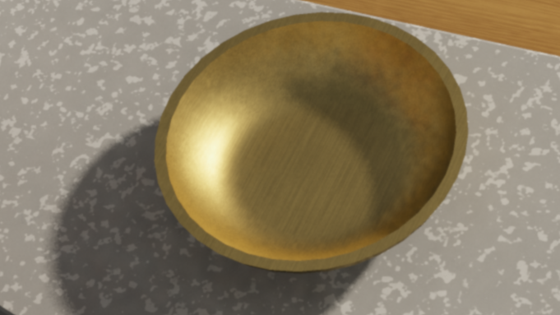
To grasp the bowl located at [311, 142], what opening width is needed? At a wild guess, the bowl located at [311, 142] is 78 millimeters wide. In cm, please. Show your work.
Distance ≈ 49.1 cm
Endpoints: (158, 179), (464, 106)
Apparent size = √((464 − 158)² + (179 − 106)²) = 315 px
Focal length ≈ 1980 px
True size = distance × apparent size / focal length = 49.1 × 315 / 1980 = 7.8 cm
